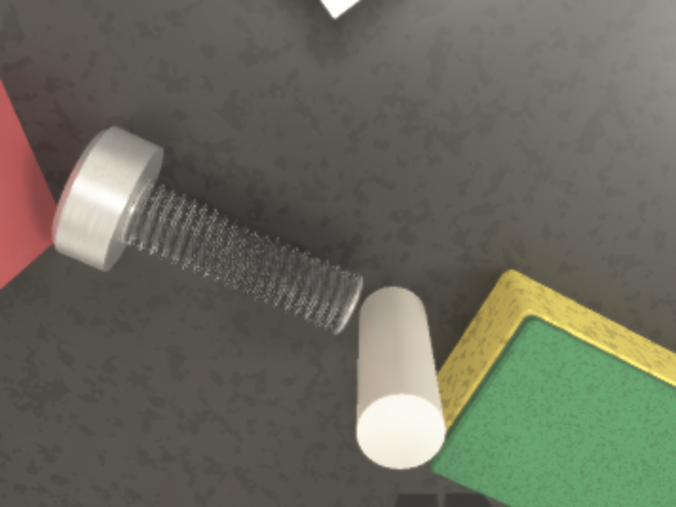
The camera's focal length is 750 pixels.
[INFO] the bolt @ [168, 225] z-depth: 20.5 cm
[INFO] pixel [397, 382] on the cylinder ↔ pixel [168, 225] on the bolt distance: 7.6 cm
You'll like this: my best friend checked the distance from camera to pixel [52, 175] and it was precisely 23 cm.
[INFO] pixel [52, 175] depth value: 23 cm
